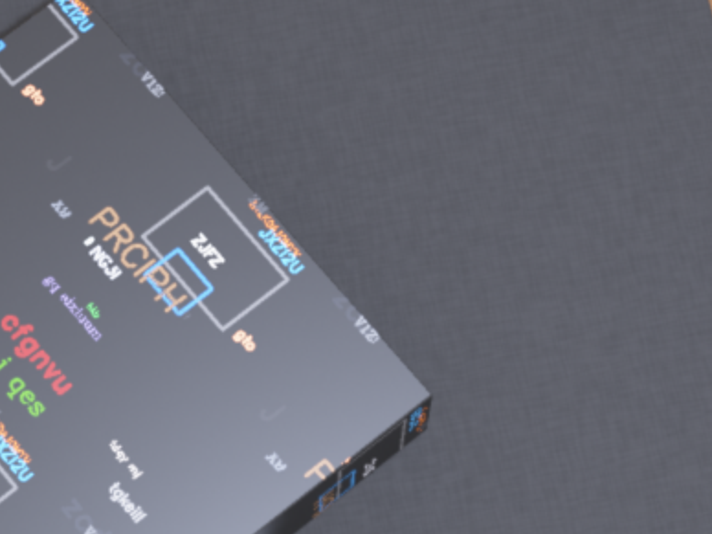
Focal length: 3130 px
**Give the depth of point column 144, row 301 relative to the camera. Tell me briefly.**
1.48 metres or so.

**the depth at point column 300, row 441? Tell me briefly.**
Close to 1.46 metres.

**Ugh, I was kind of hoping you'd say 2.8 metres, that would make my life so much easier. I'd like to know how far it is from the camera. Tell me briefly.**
That's 1.46 metres.

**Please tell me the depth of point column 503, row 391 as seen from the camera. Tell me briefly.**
1.53 metres from the camera.

